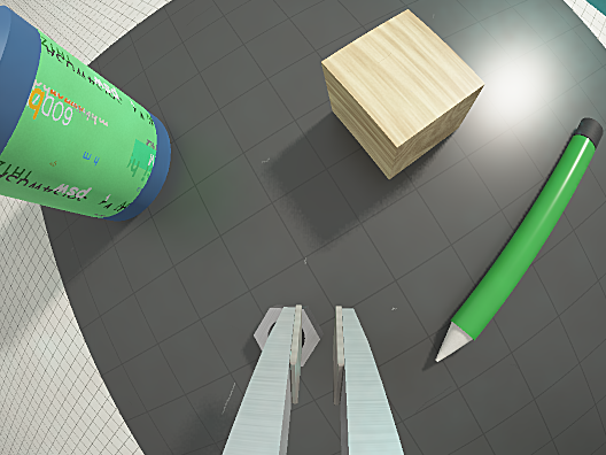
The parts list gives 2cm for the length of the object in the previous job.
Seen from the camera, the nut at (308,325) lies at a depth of 15cm.
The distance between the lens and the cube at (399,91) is 12cm.
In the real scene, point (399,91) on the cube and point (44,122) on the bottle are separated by 13cm, point to point.
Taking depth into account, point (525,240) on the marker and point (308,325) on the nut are 10cm apart.
